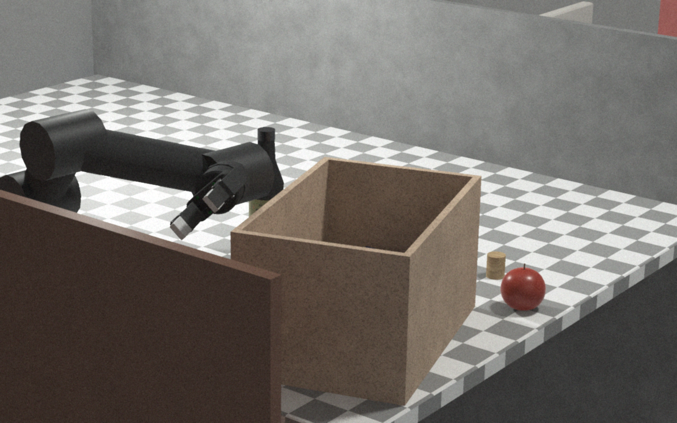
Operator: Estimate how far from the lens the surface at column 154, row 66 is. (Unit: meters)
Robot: 3.69 m
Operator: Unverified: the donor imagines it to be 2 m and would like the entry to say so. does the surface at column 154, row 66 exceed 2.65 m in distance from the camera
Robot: Yes
